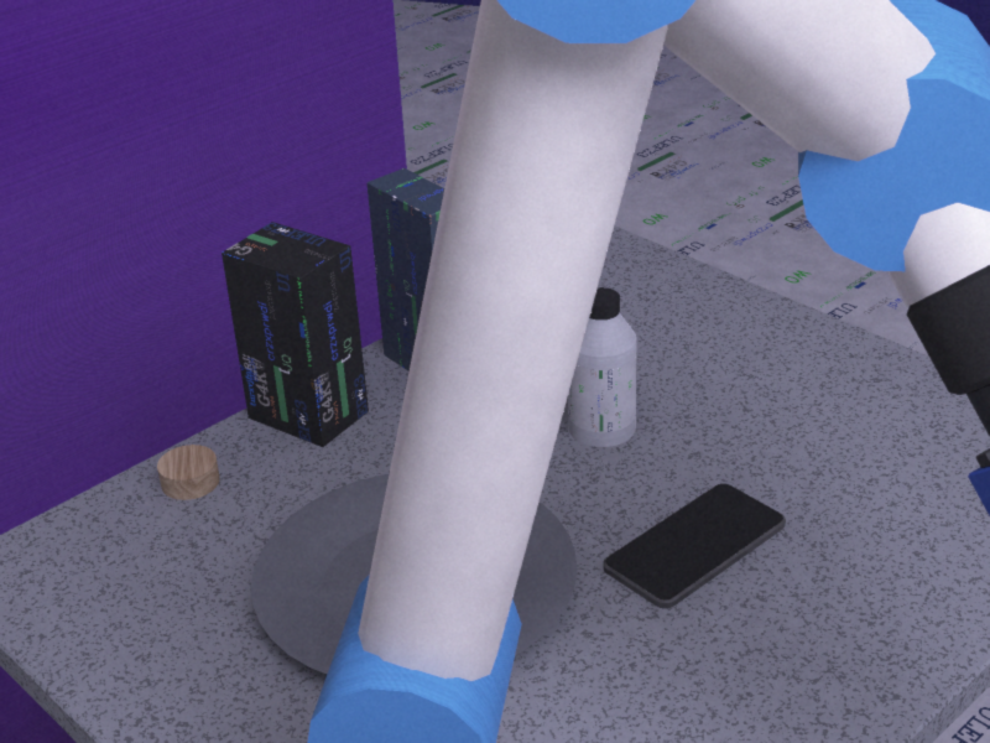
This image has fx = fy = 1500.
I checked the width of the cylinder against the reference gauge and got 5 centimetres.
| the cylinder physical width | 5 centimetres |
